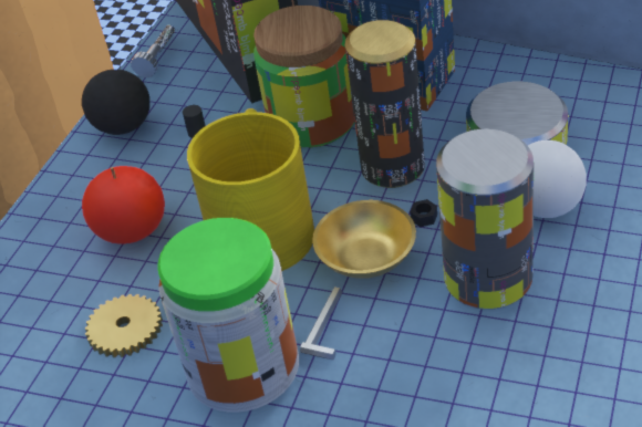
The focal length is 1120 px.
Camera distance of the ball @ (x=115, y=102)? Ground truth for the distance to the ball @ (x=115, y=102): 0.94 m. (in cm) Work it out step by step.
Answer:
Distance ≈ 94.0 cm (given)
So the depth is 94.0 cm.
